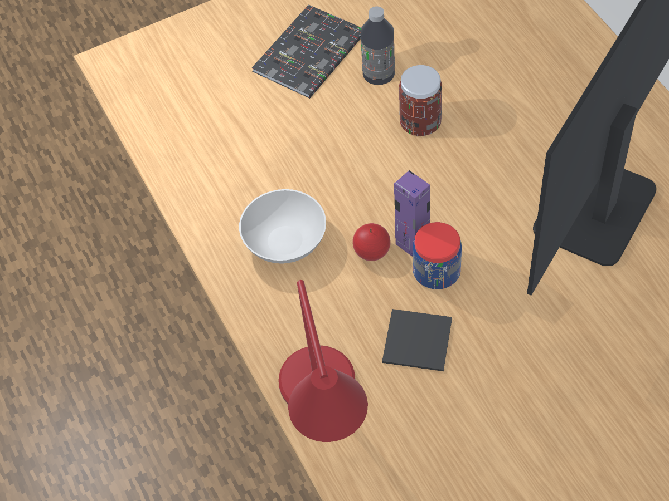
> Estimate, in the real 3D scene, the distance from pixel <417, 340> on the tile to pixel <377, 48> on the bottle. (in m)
0.62 metres
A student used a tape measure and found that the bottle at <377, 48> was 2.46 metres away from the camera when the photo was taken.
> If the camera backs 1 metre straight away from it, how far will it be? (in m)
3.46 metres
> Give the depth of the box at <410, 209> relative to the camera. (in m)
2.19 metres
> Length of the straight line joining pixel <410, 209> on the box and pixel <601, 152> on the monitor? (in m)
0.34 metres
